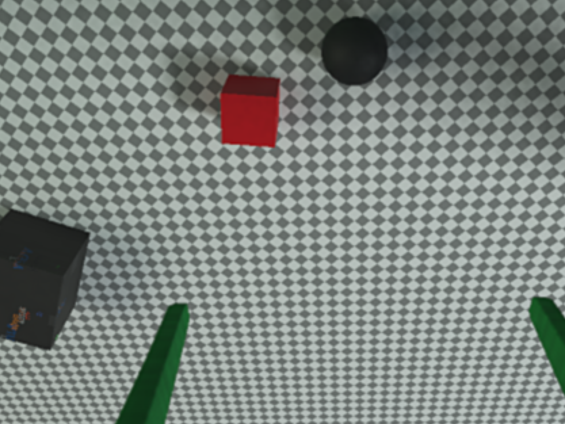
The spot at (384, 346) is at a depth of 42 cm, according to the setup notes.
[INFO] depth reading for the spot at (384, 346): 42 cm
